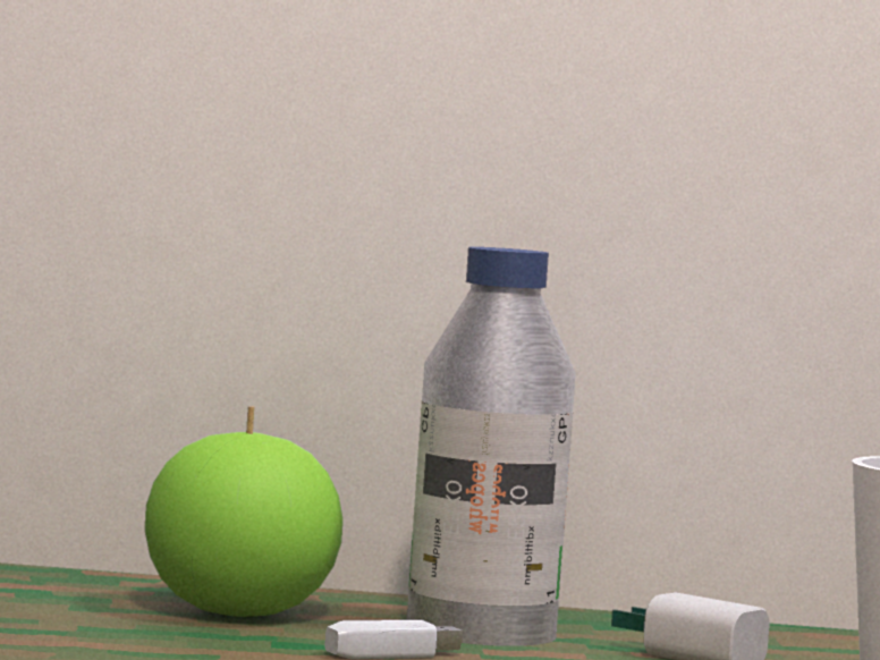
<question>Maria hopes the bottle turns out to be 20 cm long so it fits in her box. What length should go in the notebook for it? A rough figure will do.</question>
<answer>roughly 15 cm</answer>
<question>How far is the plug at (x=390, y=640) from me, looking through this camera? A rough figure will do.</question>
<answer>roughly 108 cm</answer>
